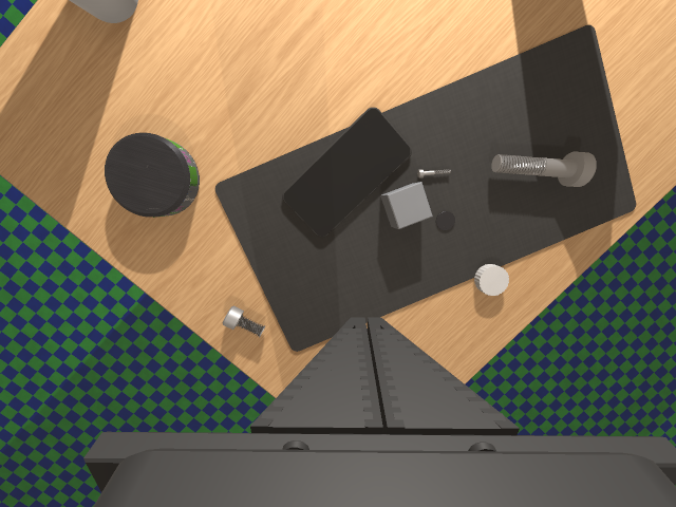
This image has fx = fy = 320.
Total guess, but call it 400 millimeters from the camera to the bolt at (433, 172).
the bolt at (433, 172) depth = 362 millimeters
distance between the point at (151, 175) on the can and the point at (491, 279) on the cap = 396 millimeters
